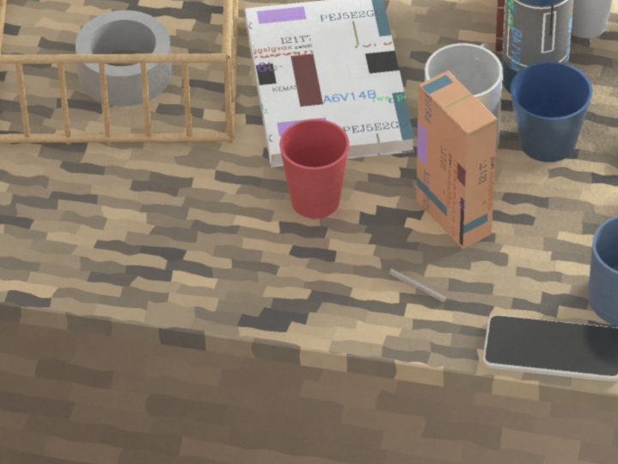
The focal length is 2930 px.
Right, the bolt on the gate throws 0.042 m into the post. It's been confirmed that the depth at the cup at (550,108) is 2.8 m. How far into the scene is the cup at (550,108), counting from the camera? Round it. 2.8 m
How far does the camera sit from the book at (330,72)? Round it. about 2.8 m
